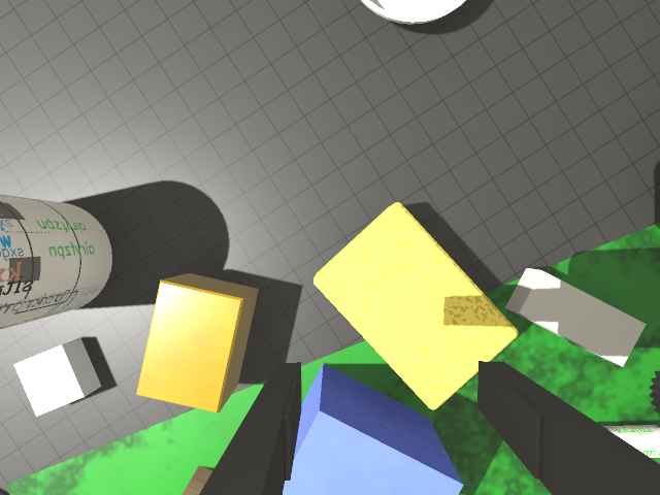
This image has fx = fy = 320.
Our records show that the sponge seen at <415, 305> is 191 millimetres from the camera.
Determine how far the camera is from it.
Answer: 191 millimetres.
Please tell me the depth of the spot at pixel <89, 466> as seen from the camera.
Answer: 225 millimetres.
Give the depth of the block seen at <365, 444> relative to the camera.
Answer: 160 millimetres.
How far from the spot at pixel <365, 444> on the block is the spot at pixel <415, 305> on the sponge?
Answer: 78 millimetres.
